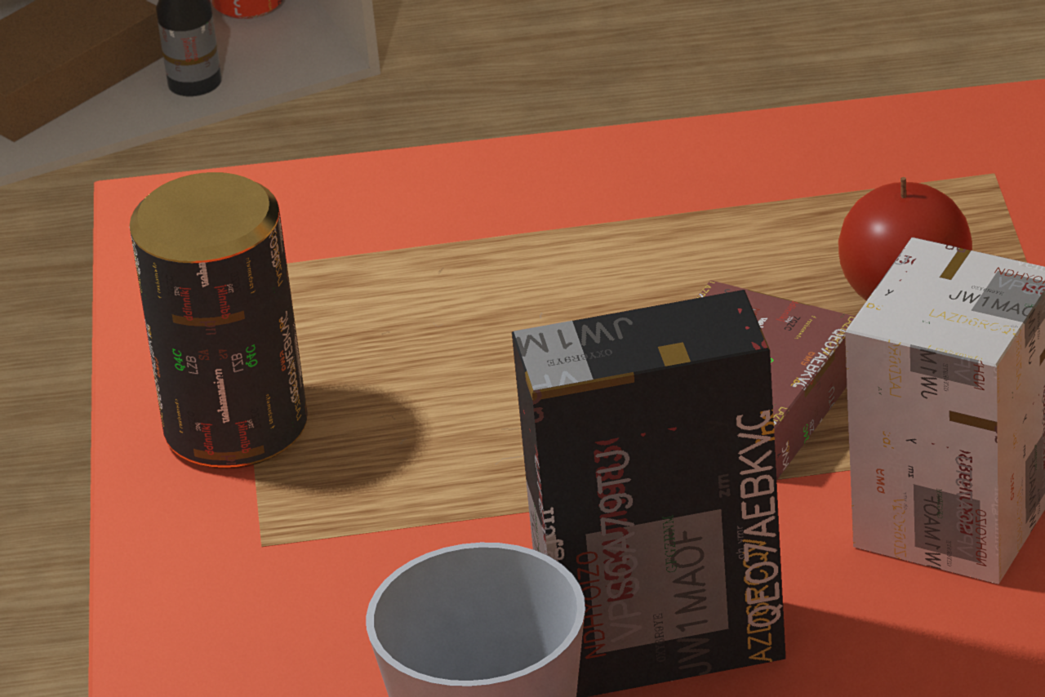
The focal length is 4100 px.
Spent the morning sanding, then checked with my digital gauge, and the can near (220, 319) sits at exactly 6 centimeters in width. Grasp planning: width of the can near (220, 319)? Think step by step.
True size ≈ 6.0 cm (as stated)
Answer: 6.0 cm
